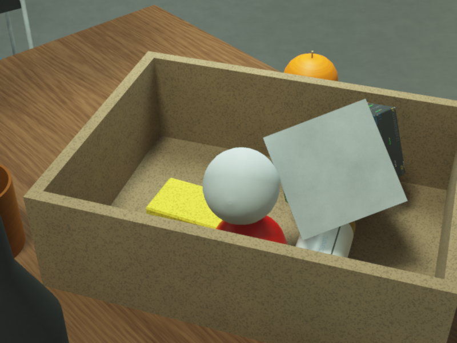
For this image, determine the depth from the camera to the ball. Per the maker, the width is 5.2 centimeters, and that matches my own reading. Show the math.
True span = 5.2 cm (as stated)
Edges: (203, 186), (279, 186)
Apparent span = 279 - 203 = 76 px
Focal length ≈ 730 px
Depth = focal length * true span / apparent span = 730 * 5.2 / 76 = 49.9 cm
